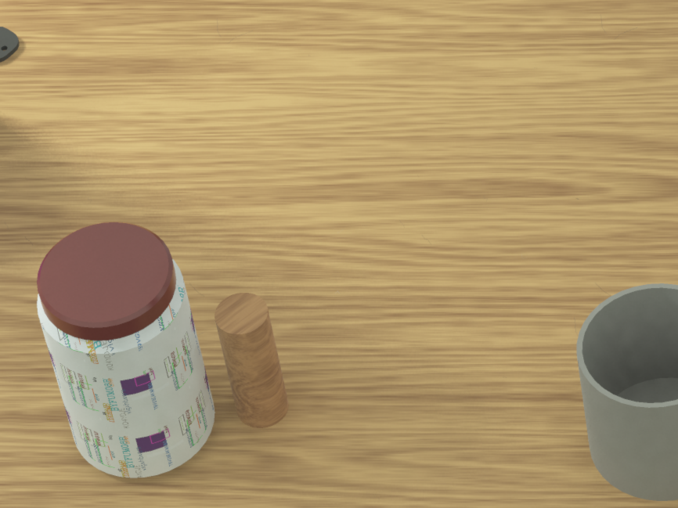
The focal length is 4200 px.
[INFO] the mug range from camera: 2.3 meters
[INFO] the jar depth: 2.21 meters
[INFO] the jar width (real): 0.08 meters
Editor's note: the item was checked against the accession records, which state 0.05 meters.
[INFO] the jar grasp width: 0.05 meters
